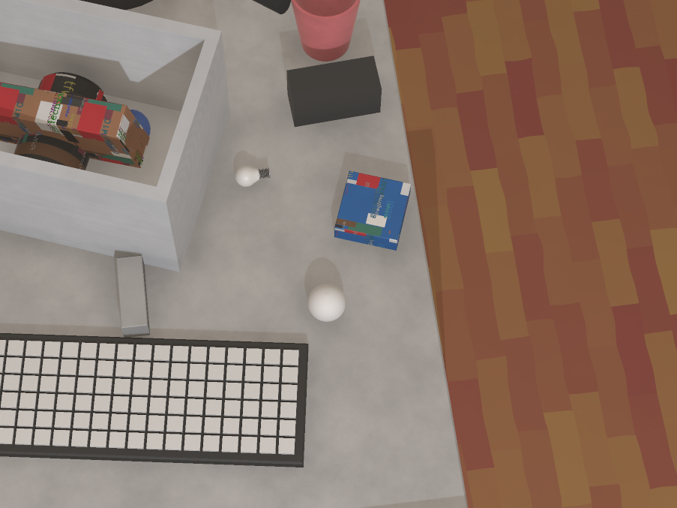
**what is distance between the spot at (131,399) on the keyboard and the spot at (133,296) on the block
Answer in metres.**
~0.11 m

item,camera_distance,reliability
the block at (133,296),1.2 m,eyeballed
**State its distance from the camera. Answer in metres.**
Roughly 1.71 m.

